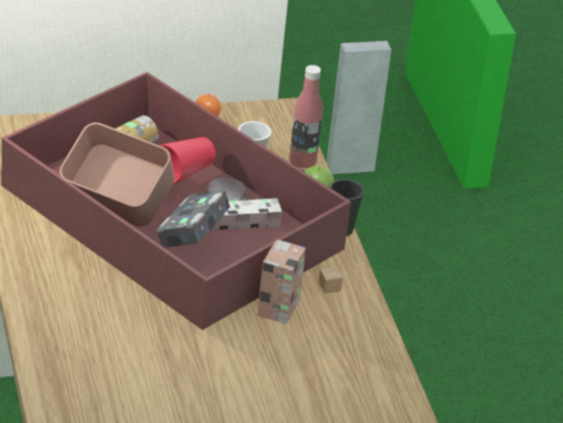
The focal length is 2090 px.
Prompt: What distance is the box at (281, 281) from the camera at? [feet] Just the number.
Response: 13.1

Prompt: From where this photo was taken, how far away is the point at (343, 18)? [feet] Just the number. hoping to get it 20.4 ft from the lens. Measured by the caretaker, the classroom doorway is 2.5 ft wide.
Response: 22.2

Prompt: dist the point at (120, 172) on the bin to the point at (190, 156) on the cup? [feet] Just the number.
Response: 0.5

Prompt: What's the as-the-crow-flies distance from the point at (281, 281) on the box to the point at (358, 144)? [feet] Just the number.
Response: 6.8

